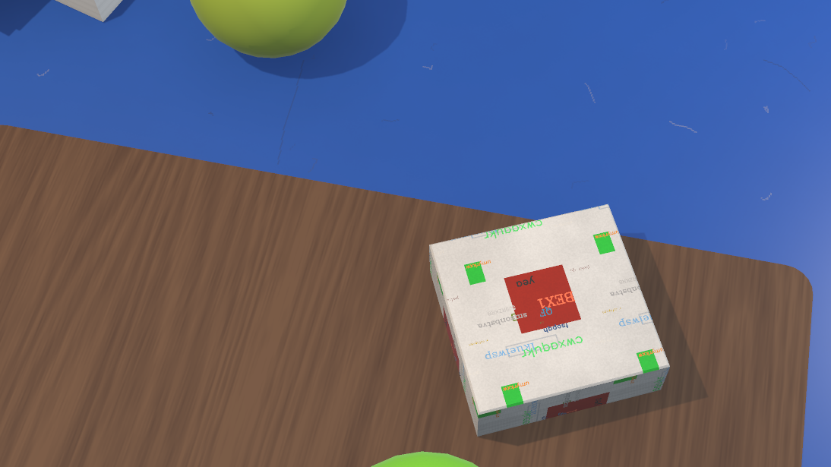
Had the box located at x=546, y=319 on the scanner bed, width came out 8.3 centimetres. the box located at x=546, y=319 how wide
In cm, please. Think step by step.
Physical span ≈ 8.3 cm, as given
So the width is 8.3 cm.
